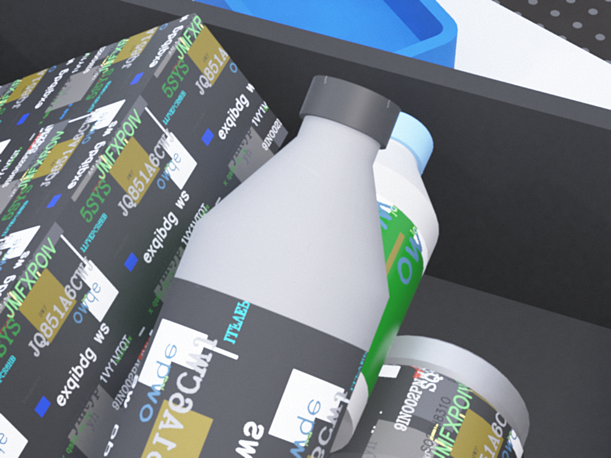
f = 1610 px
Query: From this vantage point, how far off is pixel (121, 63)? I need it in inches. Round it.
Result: 25
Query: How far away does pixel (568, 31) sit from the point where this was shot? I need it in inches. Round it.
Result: 78
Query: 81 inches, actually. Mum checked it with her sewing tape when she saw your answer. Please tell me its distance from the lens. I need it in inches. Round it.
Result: 81
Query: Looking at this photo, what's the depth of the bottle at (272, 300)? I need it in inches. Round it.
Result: 19
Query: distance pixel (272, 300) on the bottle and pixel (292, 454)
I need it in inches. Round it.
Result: 2
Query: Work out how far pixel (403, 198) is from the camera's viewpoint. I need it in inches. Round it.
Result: 24
